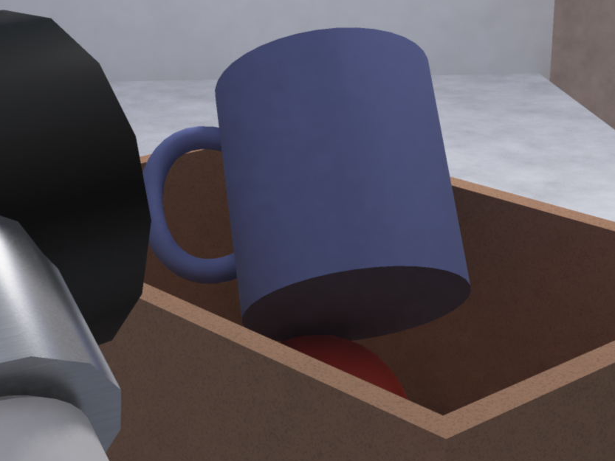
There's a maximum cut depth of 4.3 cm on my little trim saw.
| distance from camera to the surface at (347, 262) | 49.8 cm. |
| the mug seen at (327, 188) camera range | 50.9 cm. |
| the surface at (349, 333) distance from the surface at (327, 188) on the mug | 8.7 cm. |
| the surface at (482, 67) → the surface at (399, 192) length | 94.7 cm. |
